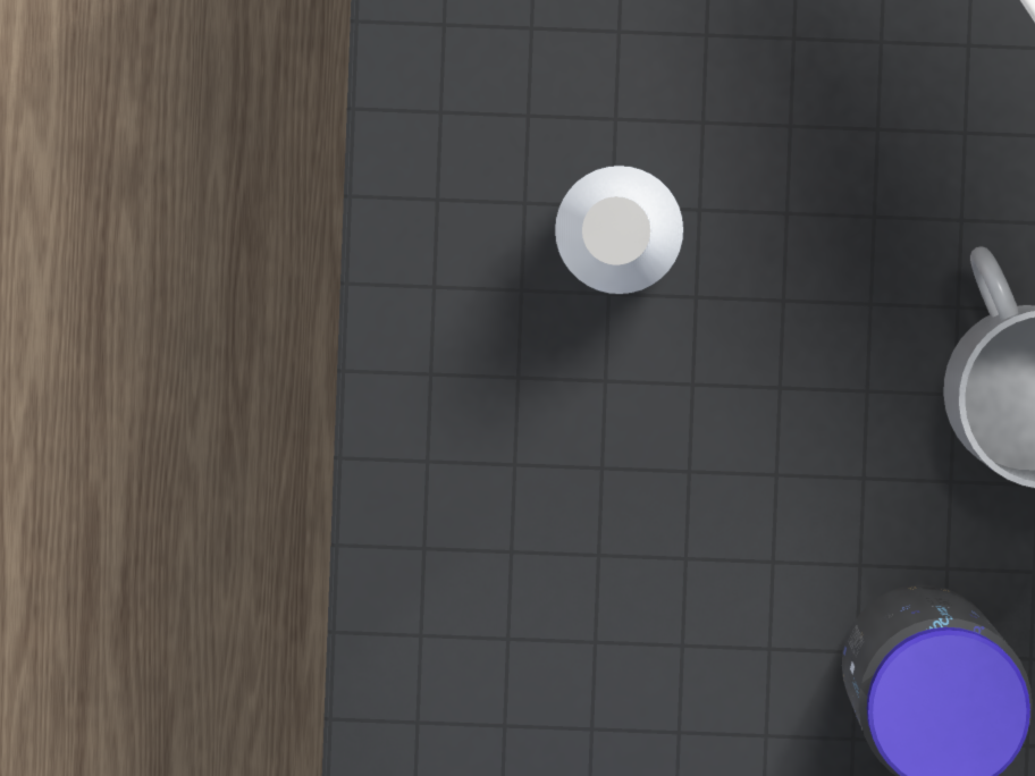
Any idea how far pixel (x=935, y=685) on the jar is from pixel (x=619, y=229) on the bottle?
approx 0.9 feet

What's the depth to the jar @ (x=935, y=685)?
The depth is 4.5 feet.

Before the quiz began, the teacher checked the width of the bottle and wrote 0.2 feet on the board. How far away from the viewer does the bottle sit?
4.4 feet from the camera.

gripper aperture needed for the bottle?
Based on your figure, 0.2 feet.

